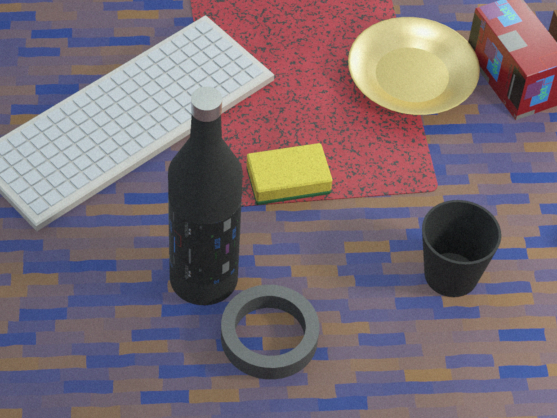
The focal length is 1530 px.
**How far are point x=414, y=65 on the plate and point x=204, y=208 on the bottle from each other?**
Taking depth into account, point x=414, y=65 on the plate and point x=204, y=208 on the bottle are 0.47 metres apart.

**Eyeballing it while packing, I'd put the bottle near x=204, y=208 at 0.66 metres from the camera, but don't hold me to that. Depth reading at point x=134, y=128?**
The range from the camera to point x=134, y=128 is 1.79 metres.

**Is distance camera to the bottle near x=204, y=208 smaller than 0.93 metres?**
No

